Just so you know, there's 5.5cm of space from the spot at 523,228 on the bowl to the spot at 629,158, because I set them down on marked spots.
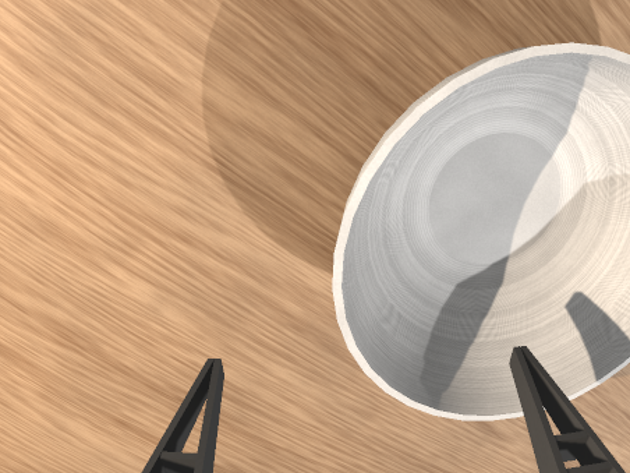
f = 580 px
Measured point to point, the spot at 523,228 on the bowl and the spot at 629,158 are 5.5cm apart.
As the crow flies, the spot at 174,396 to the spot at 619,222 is 22.1cm.
